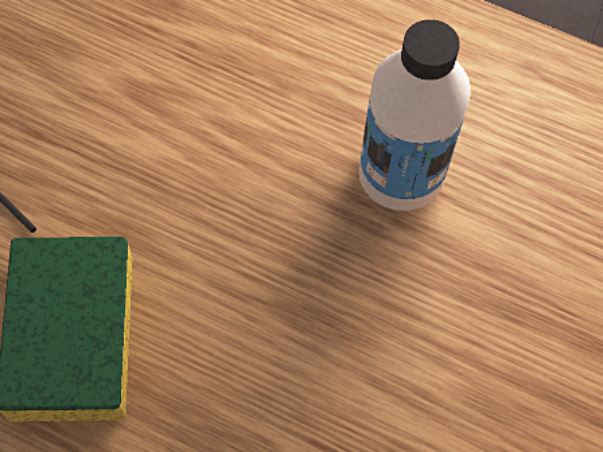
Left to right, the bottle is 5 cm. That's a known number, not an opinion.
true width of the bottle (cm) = 5
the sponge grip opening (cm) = 7
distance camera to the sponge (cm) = 56
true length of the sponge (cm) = 10
